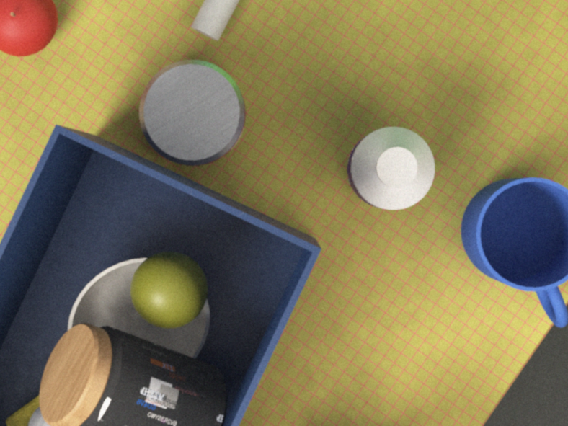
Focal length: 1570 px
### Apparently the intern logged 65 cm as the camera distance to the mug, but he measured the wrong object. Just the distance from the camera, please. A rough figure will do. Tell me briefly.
The camera depth at the mug is 128 cm.

